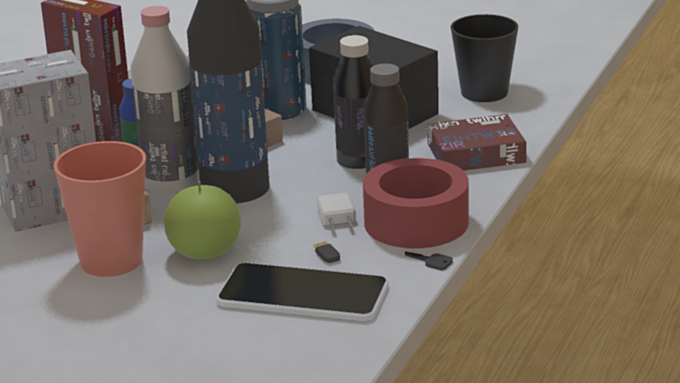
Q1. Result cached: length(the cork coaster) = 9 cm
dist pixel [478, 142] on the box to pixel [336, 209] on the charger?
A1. 20 cm

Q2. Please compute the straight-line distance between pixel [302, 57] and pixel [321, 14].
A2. 33 cm

